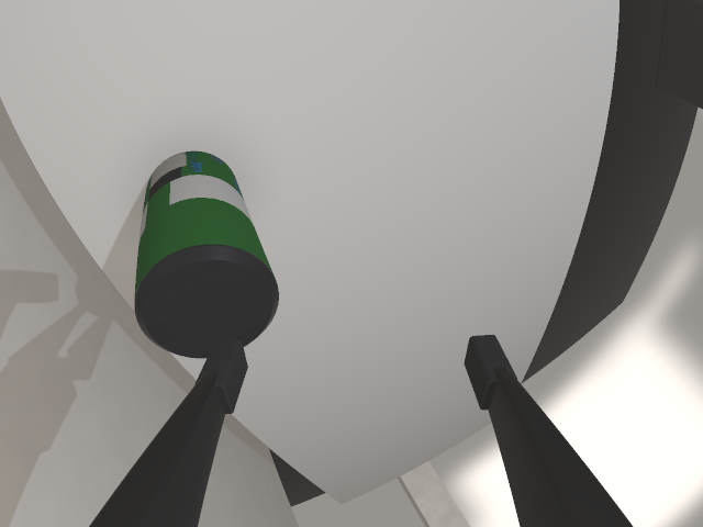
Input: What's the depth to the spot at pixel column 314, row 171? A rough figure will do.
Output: 26 cm
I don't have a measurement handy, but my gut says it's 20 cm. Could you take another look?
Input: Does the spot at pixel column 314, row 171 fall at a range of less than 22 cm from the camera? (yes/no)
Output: No
